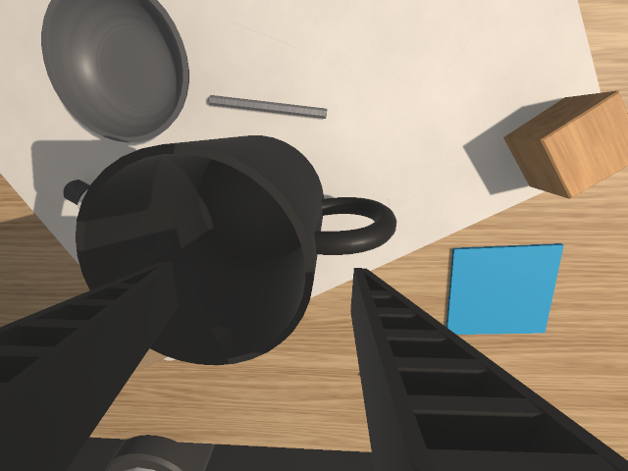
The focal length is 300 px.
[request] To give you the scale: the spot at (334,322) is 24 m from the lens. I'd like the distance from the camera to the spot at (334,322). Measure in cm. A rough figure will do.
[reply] That 24 m doesn't fit this picture. I'd estimate 24 centimetres.
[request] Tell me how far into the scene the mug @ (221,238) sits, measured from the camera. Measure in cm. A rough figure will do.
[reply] About 21 centimetres.
